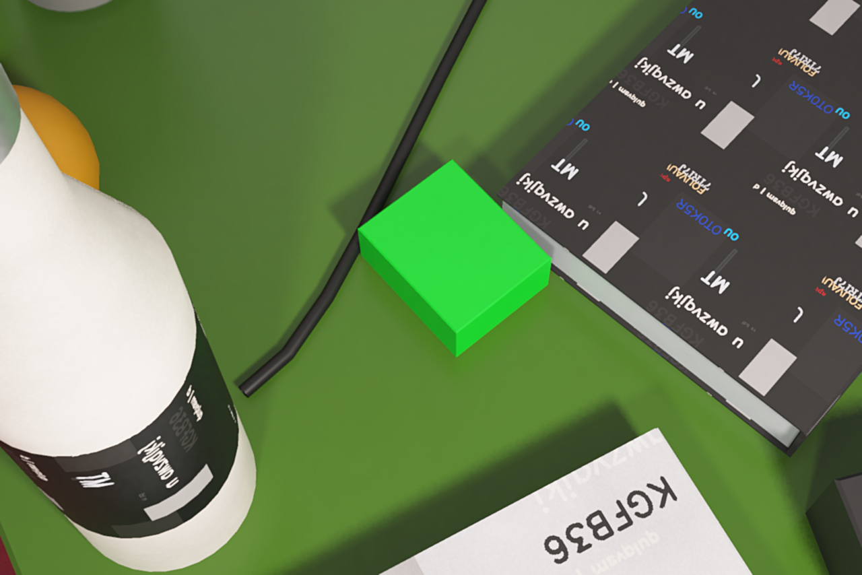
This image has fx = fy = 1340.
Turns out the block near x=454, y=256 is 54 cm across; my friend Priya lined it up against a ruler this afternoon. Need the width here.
Roughly 54 mm. The 54 cm figure must have the wrong number or unit.

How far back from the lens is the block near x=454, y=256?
approx. 448 mm

